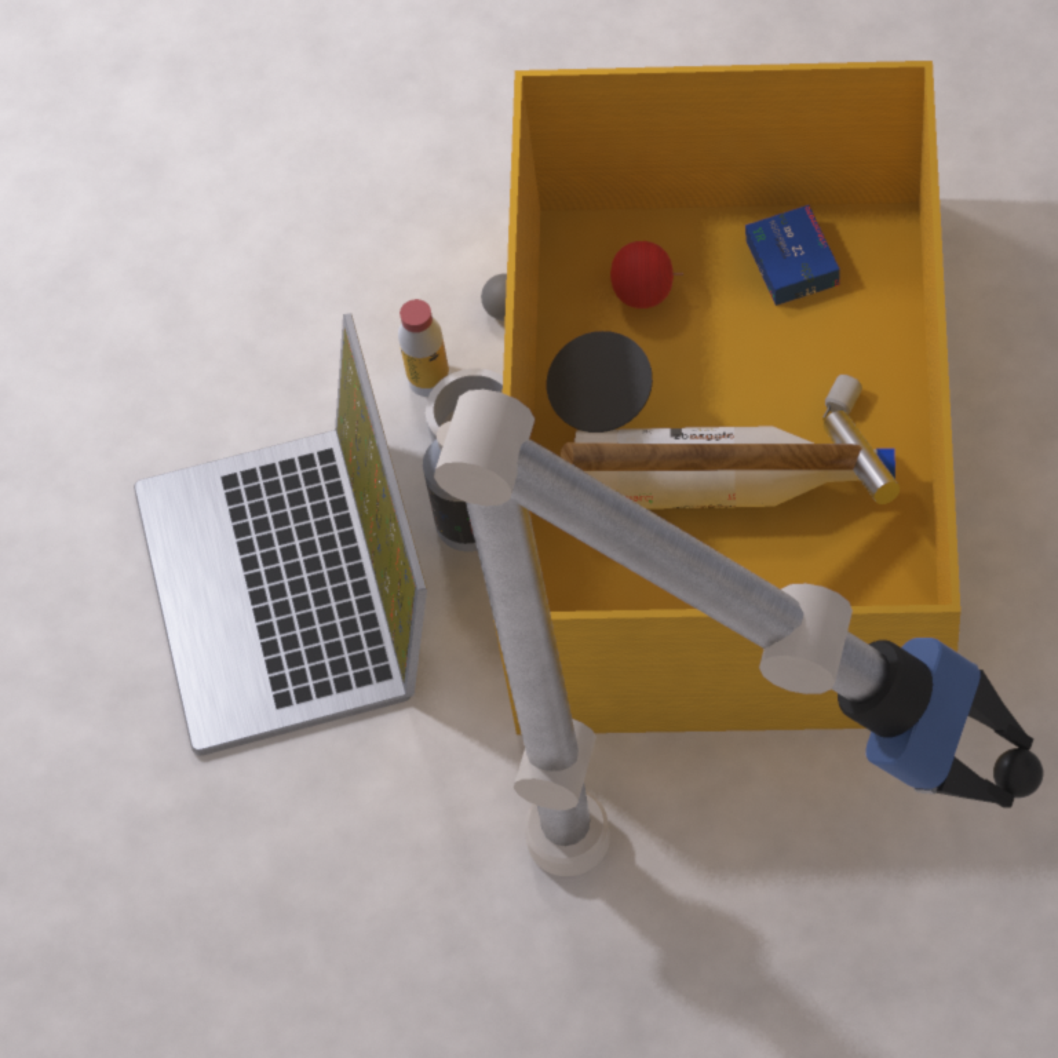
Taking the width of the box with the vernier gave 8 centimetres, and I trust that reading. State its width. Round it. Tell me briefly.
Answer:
8 centimetres
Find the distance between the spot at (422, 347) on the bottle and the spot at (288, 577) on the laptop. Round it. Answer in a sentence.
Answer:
It comes to 27 centimetres.
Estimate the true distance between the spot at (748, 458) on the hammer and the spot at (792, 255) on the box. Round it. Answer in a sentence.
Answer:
I get 34 centimetres.
